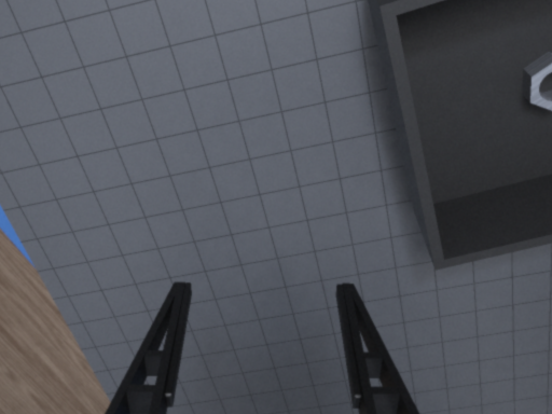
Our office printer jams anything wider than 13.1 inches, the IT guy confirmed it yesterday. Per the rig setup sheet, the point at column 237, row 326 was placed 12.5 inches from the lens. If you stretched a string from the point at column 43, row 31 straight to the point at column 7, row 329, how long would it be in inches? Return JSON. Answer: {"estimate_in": 52.7}
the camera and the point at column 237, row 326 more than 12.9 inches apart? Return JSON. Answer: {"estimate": false}
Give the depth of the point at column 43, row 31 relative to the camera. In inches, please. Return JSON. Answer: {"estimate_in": 9.3}
